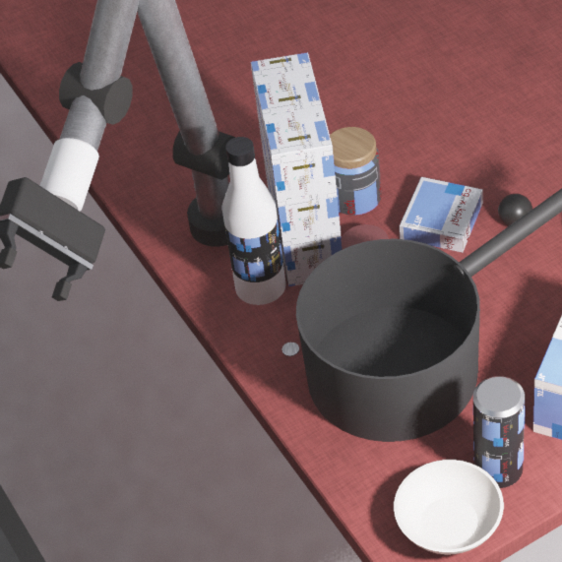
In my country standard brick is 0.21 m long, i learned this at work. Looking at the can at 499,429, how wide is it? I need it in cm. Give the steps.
Distance from the camera ≈ 174.1 cm
Edge pixels: (473, 432), (523, 432)
Apparent size = 523 − 473 = 50 px
Focal length ≈ 1690 px
Physical size = distance from the camera × apparent size / focal length = 174.1 × 50 / 1690 = 5.2 cm
